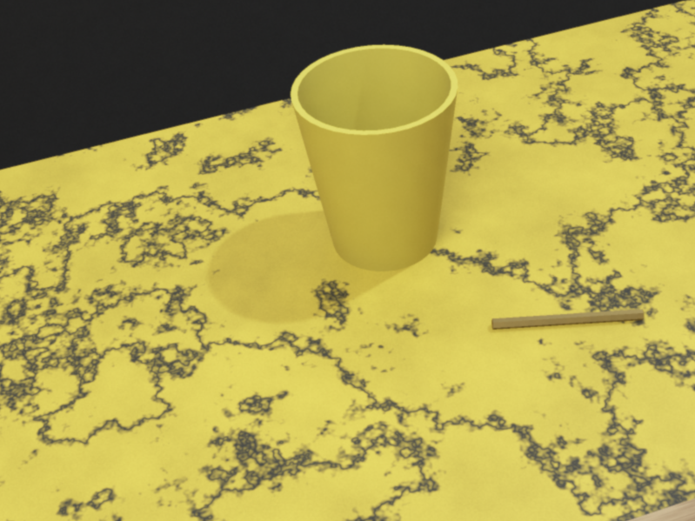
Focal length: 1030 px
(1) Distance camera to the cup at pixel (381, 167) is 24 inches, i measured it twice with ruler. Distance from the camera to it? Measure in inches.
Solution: That's 24 inches.
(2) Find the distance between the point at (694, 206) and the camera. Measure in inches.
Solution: 27.7 inches from the camera.
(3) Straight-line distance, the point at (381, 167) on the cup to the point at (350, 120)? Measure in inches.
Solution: I get 3.5 inches.
